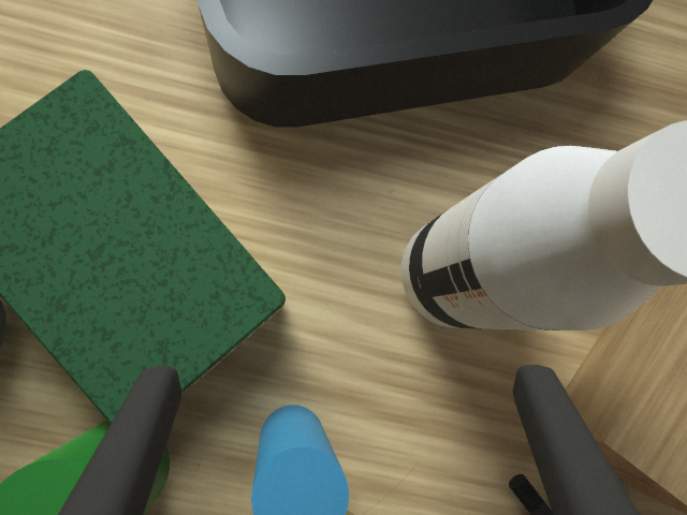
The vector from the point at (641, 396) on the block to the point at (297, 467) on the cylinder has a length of 130 mm.
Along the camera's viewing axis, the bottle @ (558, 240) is 123 mm out.
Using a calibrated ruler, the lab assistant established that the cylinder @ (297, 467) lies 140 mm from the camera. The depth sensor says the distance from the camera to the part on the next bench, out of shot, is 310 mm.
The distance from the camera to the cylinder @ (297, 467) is 140 mm.
